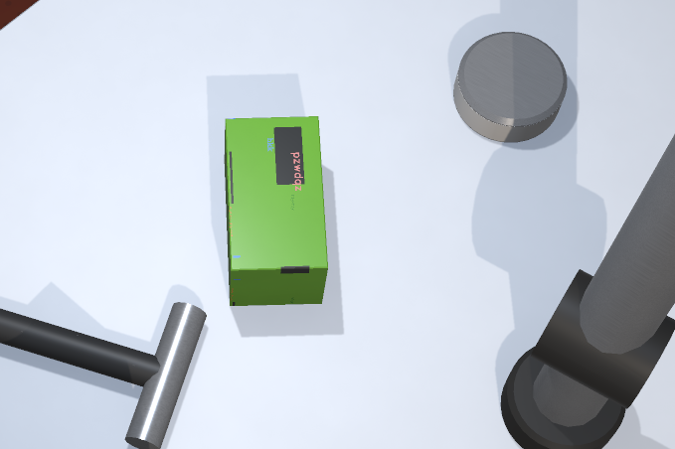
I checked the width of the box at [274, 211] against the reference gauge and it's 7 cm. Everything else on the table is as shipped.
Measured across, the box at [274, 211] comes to 7 cm.
